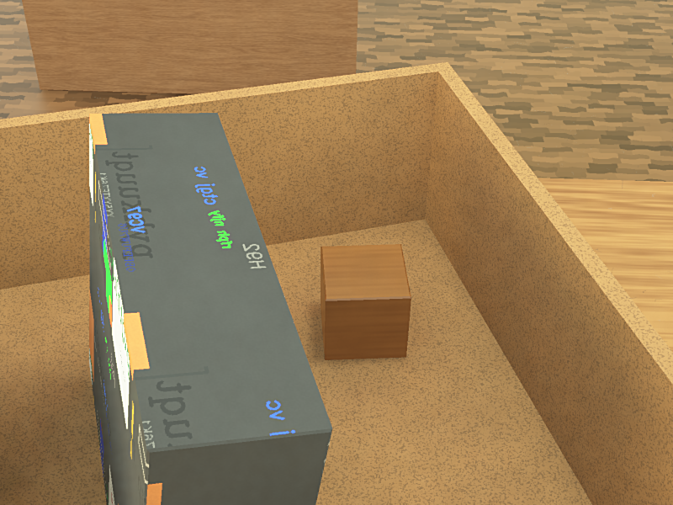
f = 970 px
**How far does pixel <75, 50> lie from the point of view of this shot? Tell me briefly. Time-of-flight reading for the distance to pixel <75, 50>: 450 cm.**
It's 450 cm, as stated.

